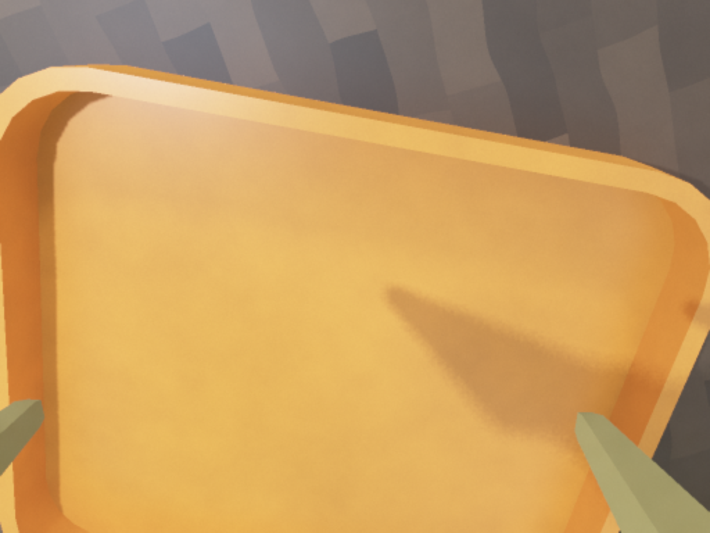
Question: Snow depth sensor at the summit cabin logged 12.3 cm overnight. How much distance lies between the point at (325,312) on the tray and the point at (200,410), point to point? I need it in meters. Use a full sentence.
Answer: Going straight from the point at (325,312) on the tray to the point at (200,410) covers 0.076 metres.

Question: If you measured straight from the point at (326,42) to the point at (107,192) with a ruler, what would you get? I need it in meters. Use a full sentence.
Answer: The Euclidean distance from the point at (326,42) to the point at (107,192) measures 0.103 metres.

